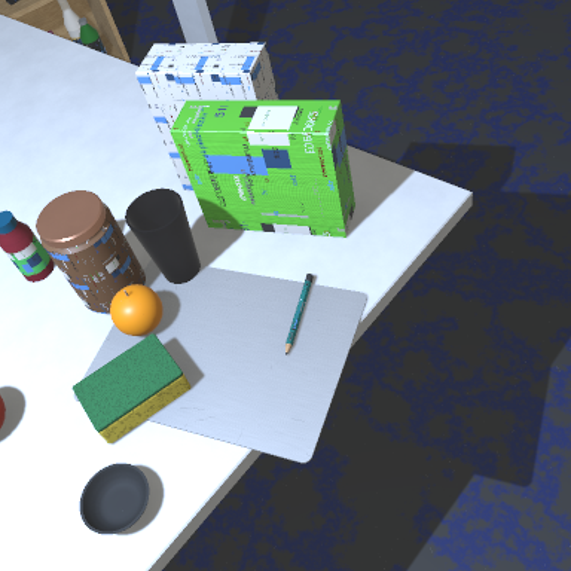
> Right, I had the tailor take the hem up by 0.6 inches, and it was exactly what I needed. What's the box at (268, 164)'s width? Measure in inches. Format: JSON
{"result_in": 8}
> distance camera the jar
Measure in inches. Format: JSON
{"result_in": 30.3}
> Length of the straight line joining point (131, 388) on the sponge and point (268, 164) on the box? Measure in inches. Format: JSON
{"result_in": 12}
